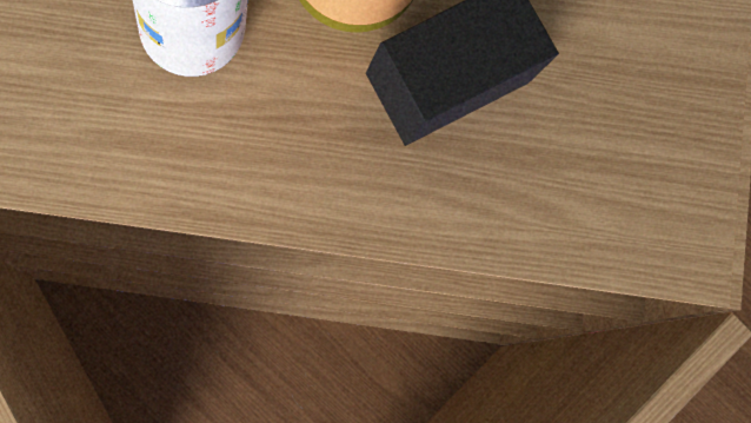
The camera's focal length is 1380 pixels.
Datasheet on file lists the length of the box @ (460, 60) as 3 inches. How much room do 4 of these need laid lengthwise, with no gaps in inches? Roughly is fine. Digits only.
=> 12
